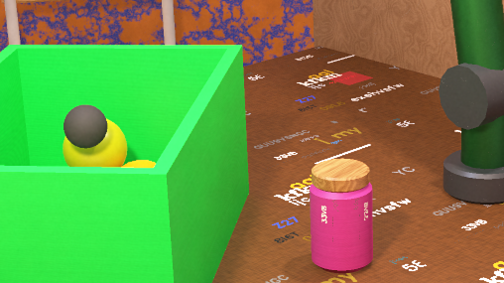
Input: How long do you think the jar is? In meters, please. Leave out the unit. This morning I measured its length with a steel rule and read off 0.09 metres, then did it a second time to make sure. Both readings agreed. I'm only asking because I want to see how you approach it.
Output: 0.09
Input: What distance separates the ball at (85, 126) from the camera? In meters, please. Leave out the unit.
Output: 1.07
